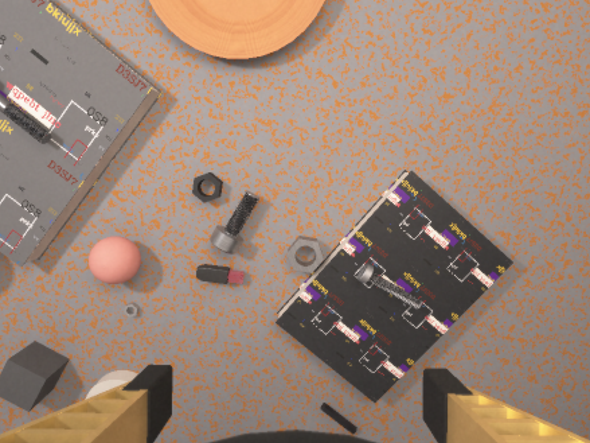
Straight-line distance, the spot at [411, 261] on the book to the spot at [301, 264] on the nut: 10.7 cm.
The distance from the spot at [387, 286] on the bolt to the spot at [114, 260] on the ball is 25.4 cm.
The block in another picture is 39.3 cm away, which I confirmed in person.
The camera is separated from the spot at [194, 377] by 44.2 cm.
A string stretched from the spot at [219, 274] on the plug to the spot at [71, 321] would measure 17.2 cm.
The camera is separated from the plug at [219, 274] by 40.9 cm.
